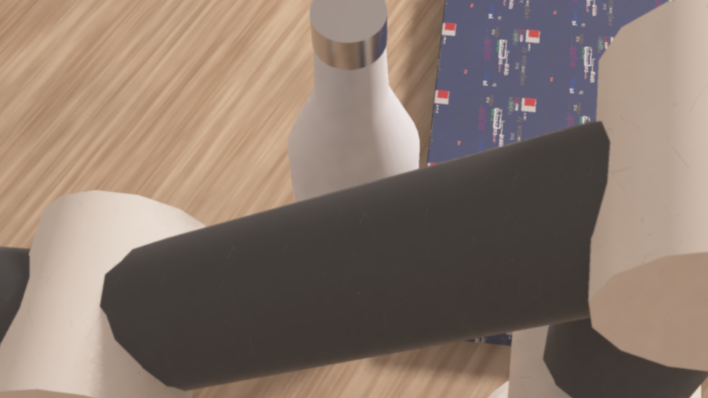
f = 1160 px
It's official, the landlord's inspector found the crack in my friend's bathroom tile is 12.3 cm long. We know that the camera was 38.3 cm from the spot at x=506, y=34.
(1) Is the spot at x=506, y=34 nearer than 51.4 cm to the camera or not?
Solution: Yes
